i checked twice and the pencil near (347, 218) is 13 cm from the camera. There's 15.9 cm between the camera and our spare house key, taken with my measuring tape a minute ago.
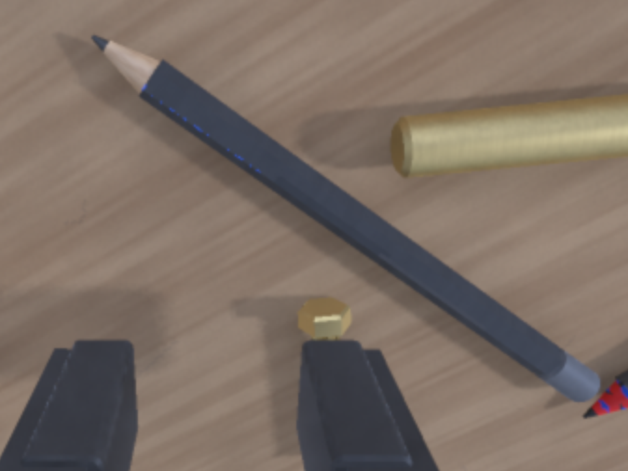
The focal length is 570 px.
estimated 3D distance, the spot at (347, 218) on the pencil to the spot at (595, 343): 7.9 cm
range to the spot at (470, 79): 13.3 cm
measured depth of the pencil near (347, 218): 13 cm
